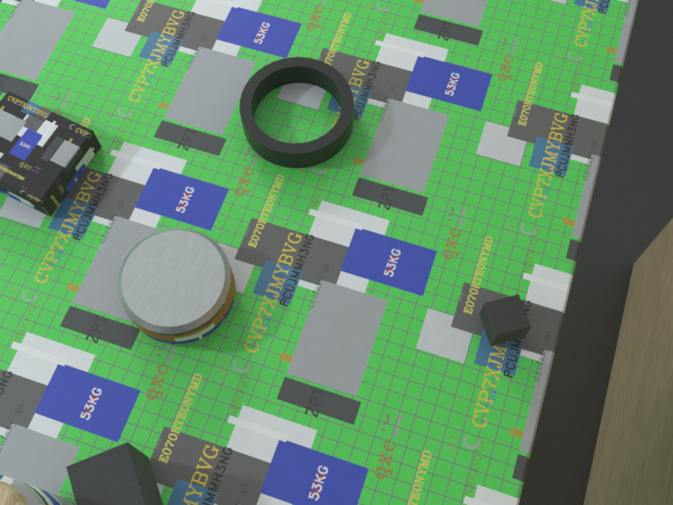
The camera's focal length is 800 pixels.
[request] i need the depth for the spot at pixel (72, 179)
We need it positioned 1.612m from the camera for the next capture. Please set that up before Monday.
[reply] The camera is 0.659m from the spot at pixel (72, 179).
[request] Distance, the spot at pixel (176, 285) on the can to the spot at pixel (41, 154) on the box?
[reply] Estimated: 0.168m.
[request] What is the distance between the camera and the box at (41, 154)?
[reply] 0.646m or so.
